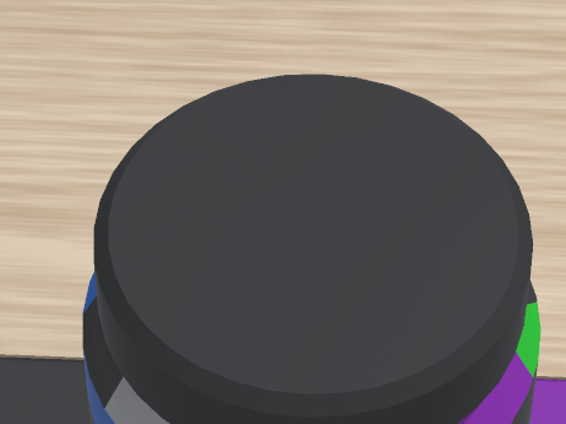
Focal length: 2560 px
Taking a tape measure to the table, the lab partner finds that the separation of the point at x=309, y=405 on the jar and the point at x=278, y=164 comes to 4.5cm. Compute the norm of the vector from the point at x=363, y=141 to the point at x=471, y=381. 4.5cm
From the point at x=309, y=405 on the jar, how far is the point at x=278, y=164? 4.5cm
